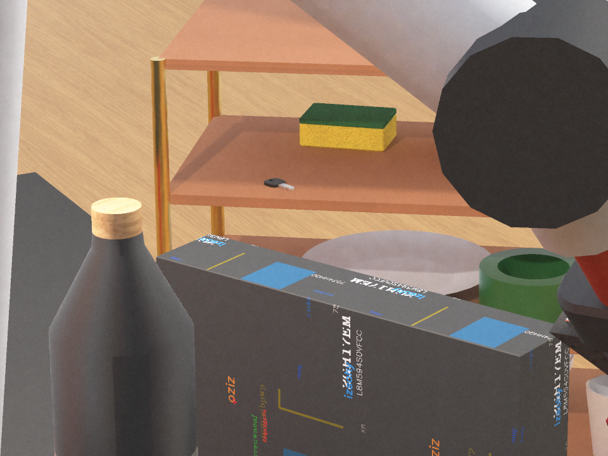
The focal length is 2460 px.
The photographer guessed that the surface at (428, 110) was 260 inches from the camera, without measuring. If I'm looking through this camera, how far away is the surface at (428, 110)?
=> approx. 189.2 inches
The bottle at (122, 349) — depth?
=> approx. 56.9 inches
